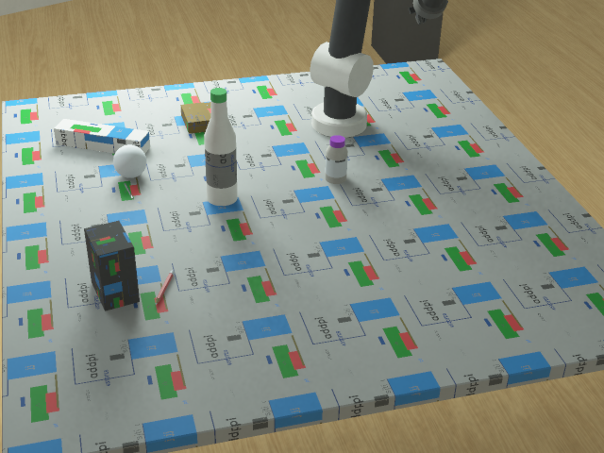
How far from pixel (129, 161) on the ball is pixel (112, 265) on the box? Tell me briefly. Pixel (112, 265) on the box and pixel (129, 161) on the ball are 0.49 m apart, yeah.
Straight line: 0.49 m.
